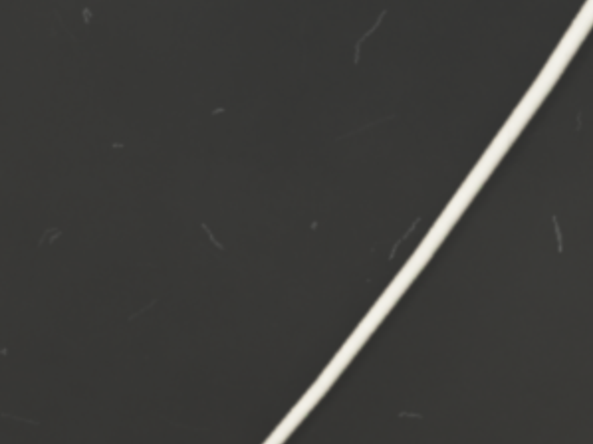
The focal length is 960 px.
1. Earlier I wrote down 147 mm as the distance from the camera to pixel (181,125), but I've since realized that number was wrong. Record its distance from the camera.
182 mm.
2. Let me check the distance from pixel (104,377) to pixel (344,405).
53 mm.
